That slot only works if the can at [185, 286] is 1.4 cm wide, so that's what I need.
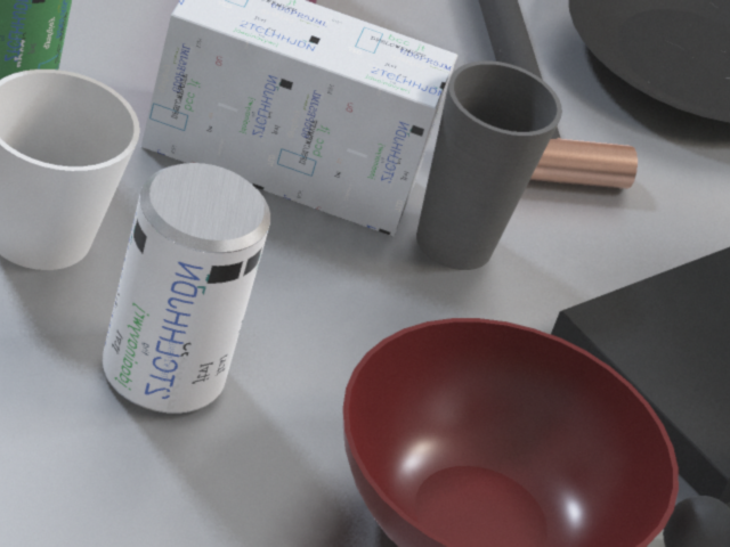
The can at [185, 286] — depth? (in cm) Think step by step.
Real size ≈ 6.5 cm
Opposite edges: (122, 270), (246, 305)
Size in the image = √((246 - 122)² + (305 - 270)²) = 129 px
Focal length ≈ 2360 px
Distance from the camera = focal length · real size / size in the image = 2360 · 6.5 / 129 = 118.9 cm
